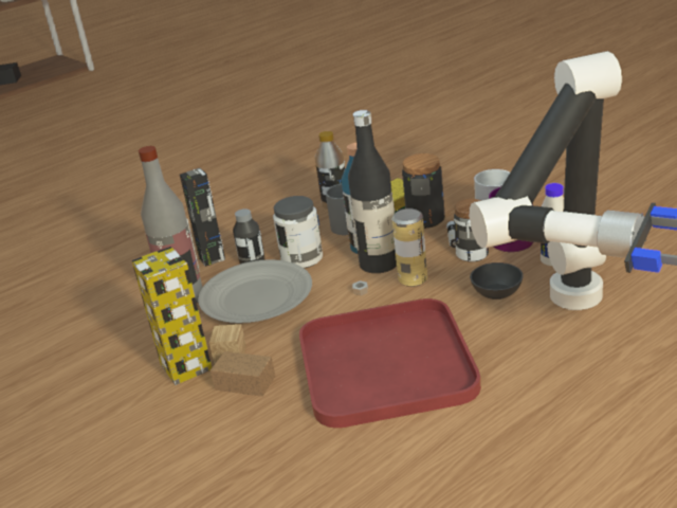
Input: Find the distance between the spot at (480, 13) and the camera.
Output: Along the camera's viewing axis, the spot at (480, 13) is 3033 mm out.
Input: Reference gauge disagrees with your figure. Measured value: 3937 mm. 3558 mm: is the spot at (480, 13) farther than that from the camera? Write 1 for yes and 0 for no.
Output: 1
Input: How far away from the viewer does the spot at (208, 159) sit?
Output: Relative to the camera, the spot at (208, 159) sits at a depth of 2860 mm.
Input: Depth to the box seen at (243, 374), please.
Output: Measured from the camera, the box seen at (243, 374) is 1747 mm away.
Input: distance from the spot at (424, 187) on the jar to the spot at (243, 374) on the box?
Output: A straight line from the spot at (424, 187) on the jar to the spot at (243, 374) on the box would be 739 mm long.
